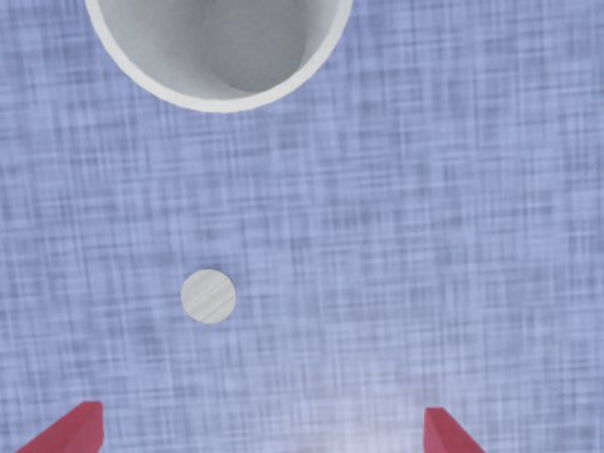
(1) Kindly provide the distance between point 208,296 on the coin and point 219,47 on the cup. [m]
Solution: 0.104m
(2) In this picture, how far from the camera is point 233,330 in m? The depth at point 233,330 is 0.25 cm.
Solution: I think there's been a mix-up: it looks like 0.252m, not 0.25 cm.
